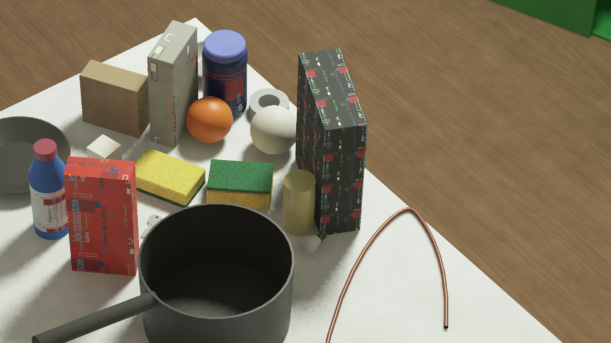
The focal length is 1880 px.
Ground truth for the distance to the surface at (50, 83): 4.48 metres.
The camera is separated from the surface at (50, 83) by 4.48 metres.
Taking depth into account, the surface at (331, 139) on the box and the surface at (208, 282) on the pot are 0.29 metres apart.
